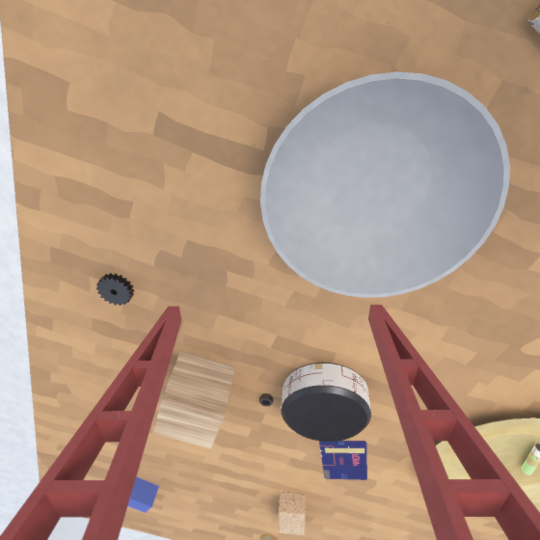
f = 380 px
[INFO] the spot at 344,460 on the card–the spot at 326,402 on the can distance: 16 cm.
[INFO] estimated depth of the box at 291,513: 50 cm.
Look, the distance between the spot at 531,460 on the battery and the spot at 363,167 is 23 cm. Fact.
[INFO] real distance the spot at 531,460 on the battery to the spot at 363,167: 23 cm.
